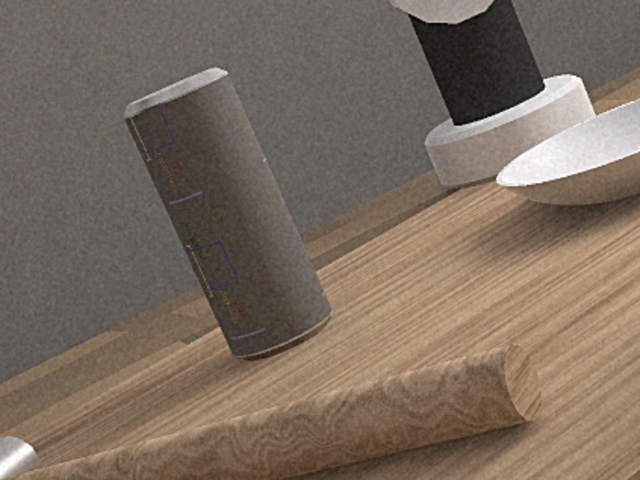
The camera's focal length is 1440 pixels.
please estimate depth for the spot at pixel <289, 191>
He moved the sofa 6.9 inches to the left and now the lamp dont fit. 162.9 inches
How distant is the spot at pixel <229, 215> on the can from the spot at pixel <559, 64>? 134.5 inches
